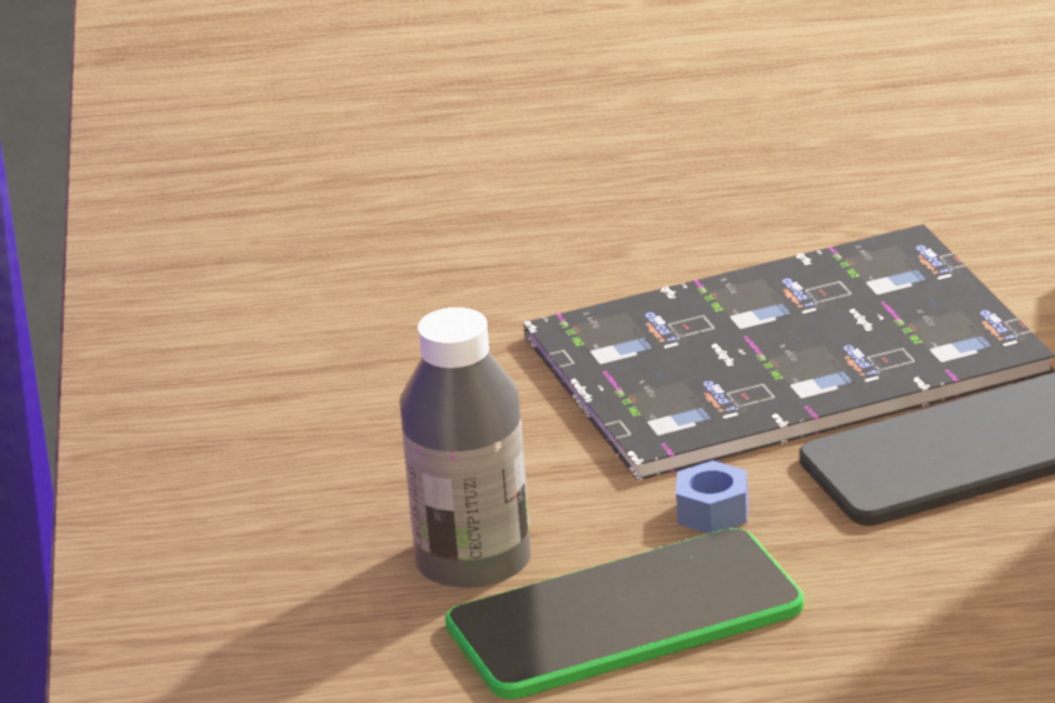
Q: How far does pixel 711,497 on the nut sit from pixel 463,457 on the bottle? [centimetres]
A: 13 cm
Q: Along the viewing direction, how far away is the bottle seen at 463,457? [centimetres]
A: 188 cm
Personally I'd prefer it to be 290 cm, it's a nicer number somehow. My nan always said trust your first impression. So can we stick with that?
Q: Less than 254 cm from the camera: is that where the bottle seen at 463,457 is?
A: yes
